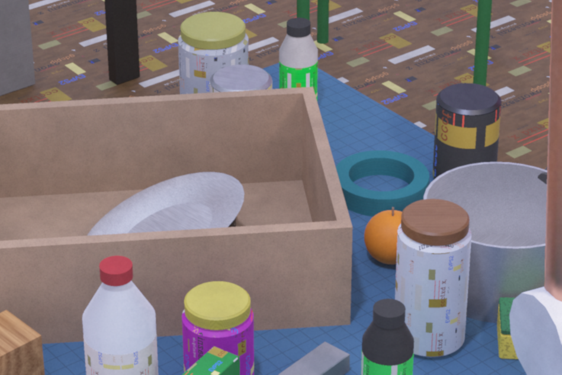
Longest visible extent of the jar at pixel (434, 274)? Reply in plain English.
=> Looks like 0.16 meters.
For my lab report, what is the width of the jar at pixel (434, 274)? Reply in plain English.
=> Looks like 0.07 meters.
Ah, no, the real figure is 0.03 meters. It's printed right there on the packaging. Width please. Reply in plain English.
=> 0.03 meters wide.
